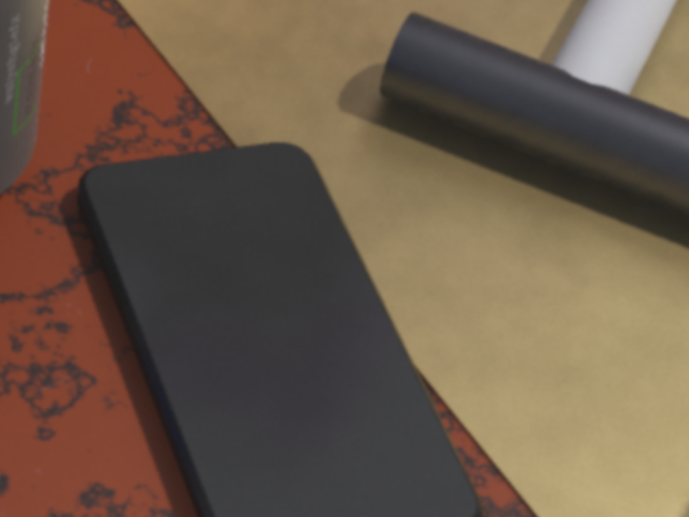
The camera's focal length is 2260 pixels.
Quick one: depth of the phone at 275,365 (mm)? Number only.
586
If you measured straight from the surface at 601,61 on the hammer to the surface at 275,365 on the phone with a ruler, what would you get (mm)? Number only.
152
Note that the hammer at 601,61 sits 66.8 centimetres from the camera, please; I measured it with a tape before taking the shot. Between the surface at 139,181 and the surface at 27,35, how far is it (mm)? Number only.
59
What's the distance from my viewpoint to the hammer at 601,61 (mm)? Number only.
668
